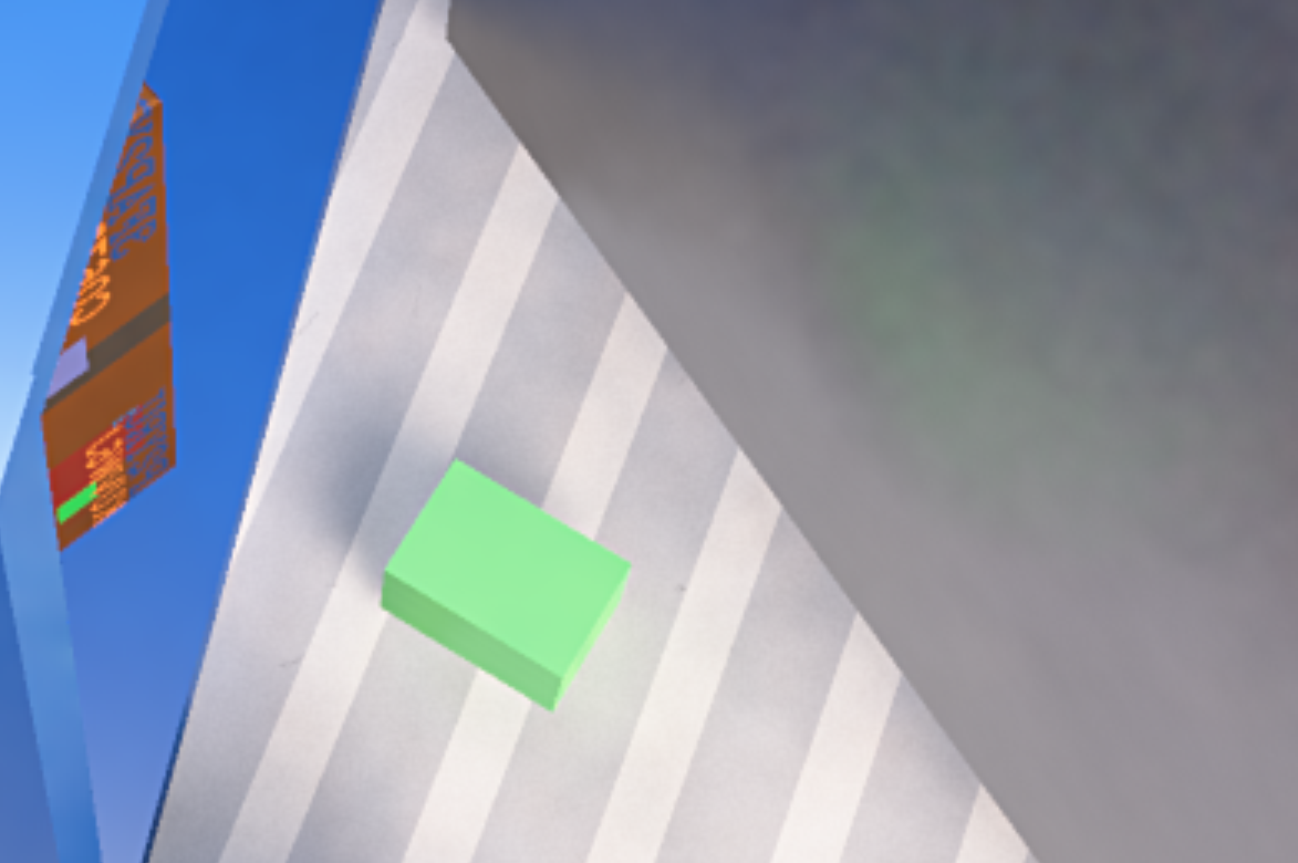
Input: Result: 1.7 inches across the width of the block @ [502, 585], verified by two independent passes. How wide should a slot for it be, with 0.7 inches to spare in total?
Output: 2.4 inches
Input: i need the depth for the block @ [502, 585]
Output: 27.3 inches
